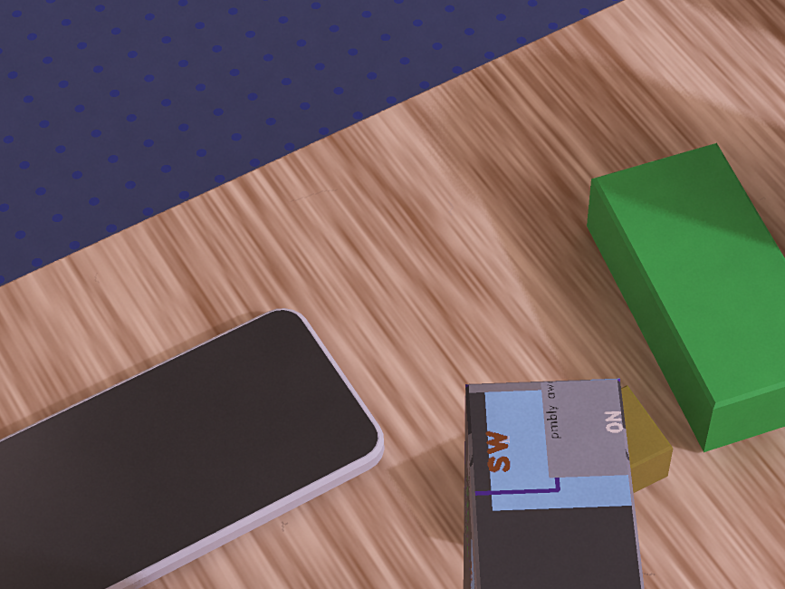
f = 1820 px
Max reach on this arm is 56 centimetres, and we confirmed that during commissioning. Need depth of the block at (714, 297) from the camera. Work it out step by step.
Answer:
Real size ≈ 5.6 cm
Edges: (641, 331), (784, 257)
Apparent size = √((784 - 641)² + (331 - 257)²) = 161 px
Distance = focal length × real size / apparent size = 1820 × 5.6 / 161 = 63.3 cm
